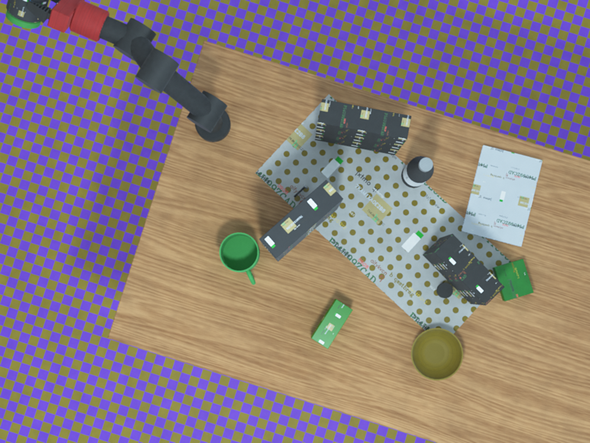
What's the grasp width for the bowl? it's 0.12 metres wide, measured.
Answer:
0.12 metres
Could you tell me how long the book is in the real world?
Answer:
0.21 metres
